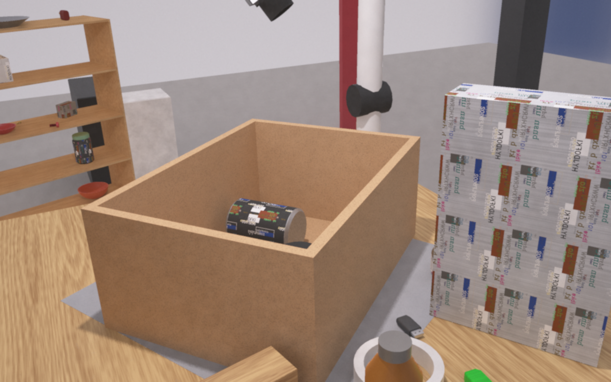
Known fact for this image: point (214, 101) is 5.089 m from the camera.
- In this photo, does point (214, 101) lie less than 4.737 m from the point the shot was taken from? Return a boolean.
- False
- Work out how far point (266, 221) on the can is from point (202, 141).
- 3.14 m
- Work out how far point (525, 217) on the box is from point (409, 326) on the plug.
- 0.228 m
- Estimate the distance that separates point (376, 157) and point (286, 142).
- 0.189 m
